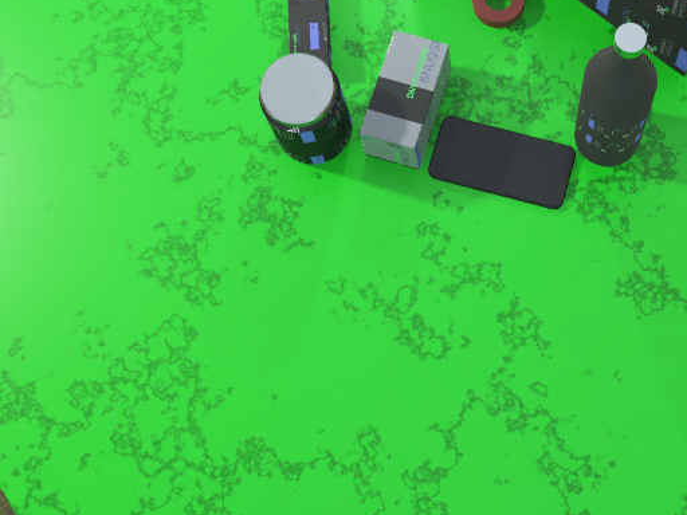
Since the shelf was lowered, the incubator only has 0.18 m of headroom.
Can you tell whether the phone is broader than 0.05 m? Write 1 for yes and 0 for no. 1
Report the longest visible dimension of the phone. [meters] 0.16 m
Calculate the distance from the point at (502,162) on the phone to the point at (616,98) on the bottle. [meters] 0.23 m
